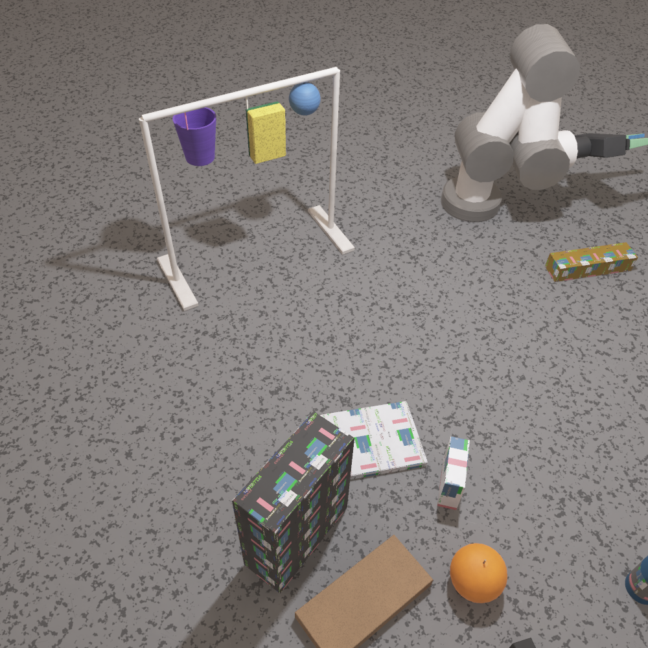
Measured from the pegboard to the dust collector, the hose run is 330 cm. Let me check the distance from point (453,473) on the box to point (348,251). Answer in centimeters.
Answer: 58.1 cm
